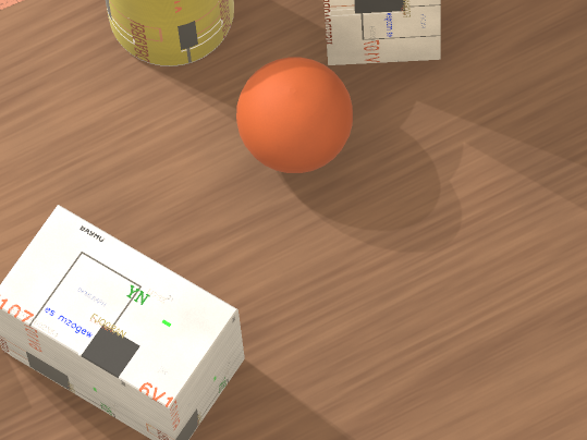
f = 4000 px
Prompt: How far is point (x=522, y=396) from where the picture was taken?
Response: ~2.25 m

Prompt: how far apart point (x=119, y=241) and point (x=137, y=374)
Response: ~0.08 m

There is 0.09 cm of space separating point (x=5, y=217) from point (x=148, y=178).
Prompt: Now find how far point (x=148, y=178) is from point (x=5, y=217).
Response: 0.09 cm can't be right. It looks like about 0.09 m.

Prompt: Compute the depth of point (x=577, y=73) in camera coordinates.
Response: ~2.33 m

